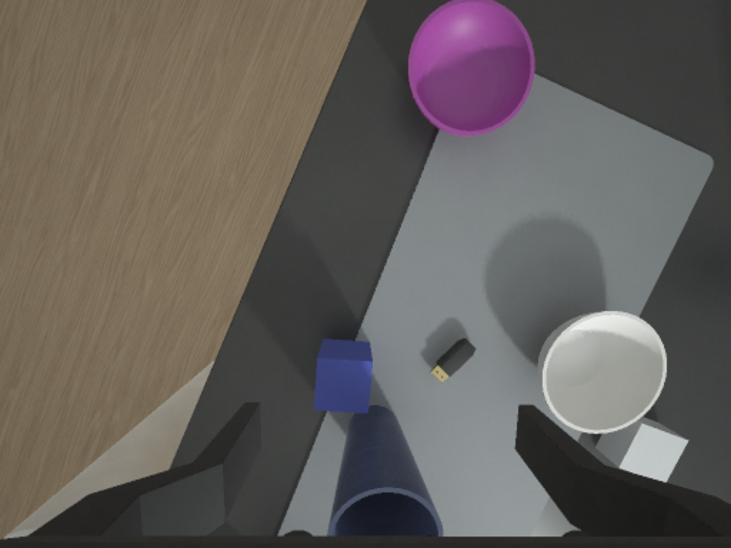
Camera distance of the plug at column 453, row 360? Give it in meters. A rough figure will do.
Its depth is about 0.24 metres.
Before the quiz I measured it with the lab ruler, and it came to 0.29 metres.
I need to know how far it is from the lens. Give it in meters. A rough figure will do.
Using the given value, 0.29 metres.
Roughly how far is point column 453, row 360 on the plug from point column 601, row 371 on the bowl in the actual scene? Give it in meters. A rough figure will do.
Straight line: 0.17 metres.
